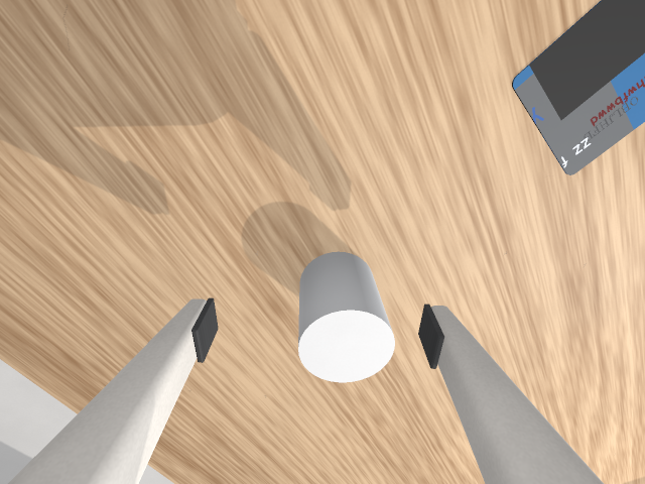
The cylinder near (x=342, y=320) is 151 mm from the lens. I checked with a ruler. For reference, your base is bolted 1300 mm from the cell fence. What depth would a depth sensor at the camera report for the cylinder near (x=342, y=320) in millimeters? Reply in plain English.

The depth is 151 mm.

